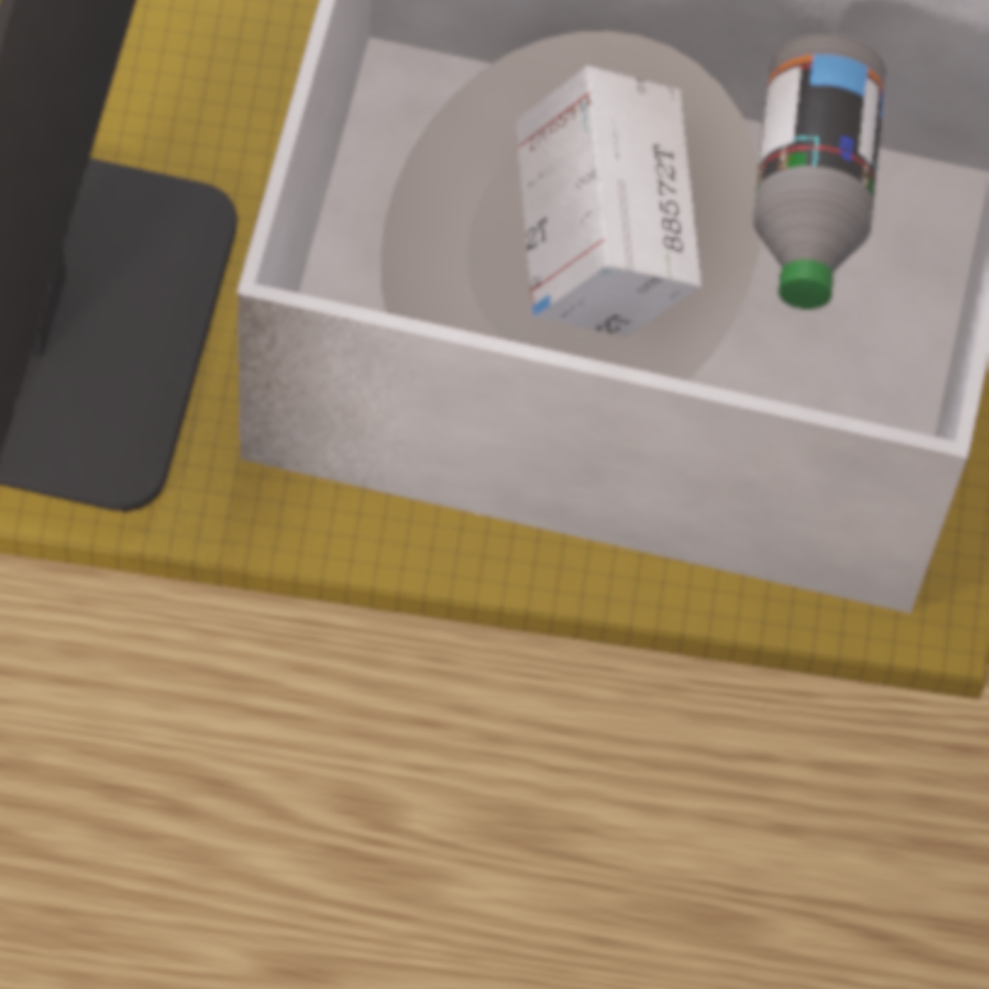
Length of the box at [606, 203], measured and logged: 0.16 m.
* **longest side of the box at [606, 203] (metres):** 0.16
